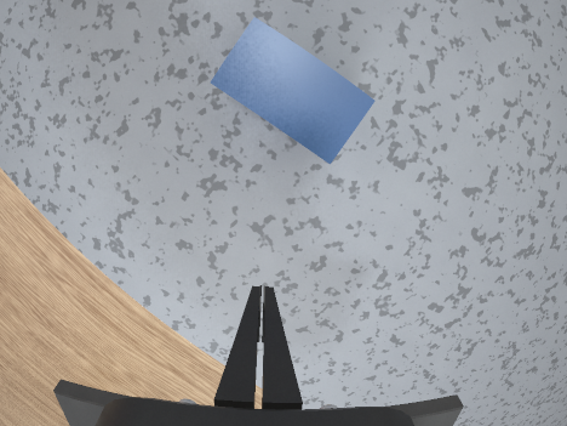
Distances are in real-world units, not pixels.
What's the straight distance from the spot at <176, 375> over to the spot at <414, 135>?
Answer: around 61.1 in
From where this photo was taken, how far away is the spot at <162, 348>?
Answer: around 53.6 in
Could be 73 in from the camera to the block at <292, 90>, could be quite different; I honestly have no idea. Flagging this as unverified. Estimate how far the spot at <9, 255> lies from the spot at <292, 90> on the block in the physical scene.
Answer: around 65.9 in
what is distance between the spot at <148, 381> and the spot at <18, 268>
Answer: around 31.4 in
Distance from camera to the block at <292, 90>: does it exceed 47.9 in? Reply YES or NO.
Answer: NO
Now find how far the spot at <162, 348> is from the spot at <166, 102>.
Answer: around 55.2 in
